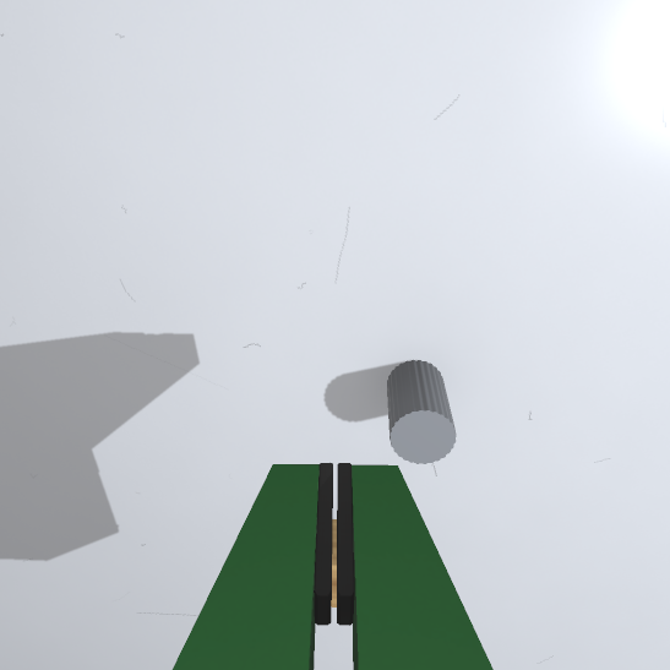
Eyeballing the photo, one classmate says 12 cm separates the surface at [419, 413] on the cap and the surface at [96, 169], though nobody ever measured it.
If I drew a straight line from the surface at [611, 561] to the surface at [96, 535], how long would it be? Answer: My estimate is 19 cm.
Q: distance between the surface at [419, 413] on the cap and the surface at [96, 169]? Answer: Somewhere around 11 cm.
